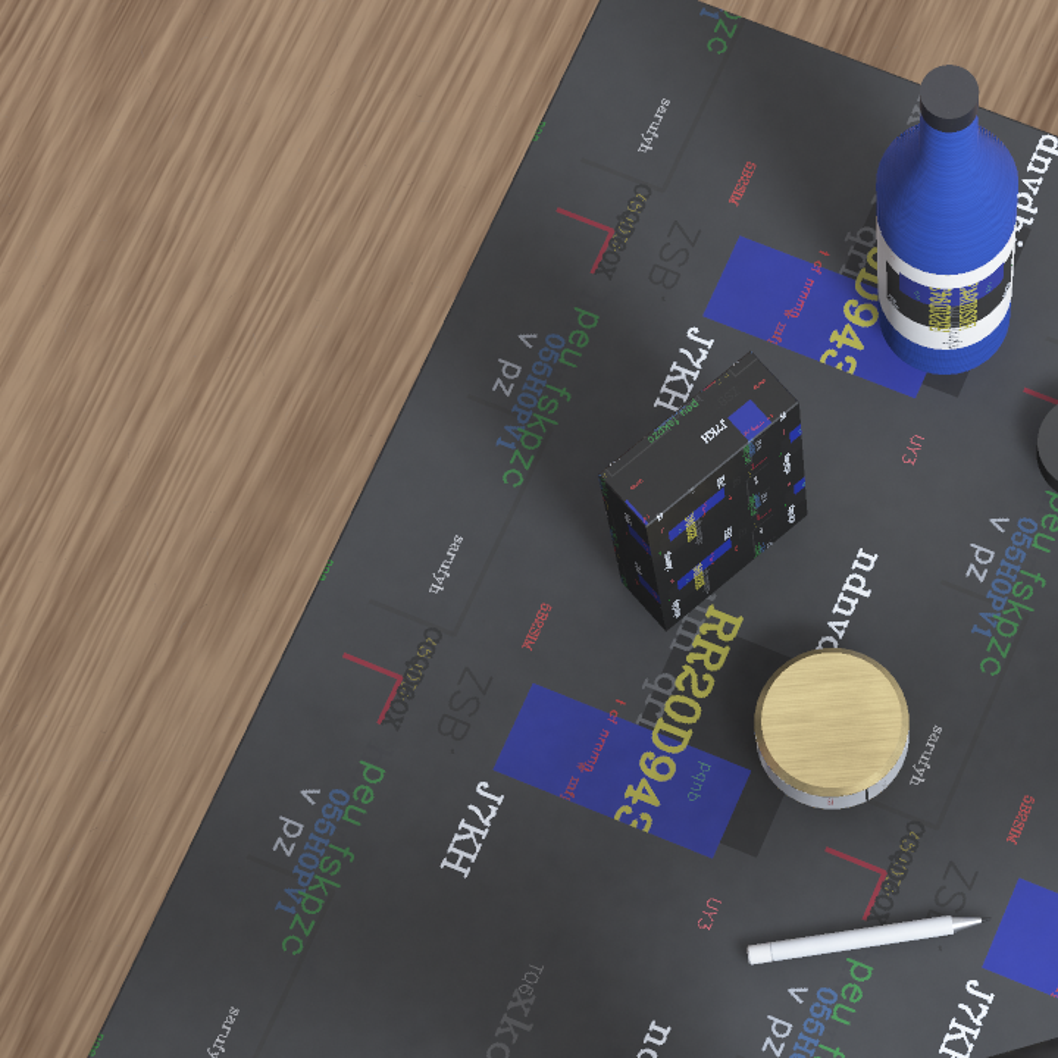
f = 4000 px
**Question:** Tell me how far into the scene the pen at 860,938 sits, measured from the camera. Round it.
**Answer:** It's 218 cm away.

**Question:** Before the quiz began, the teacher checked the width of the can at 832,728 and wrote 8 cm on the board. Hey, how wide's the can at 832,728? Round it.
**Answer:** The stated value is 8 cm.

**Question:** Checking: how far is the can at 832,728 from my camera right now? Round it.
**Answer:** The camera is 208 cm from the can at 832,728.

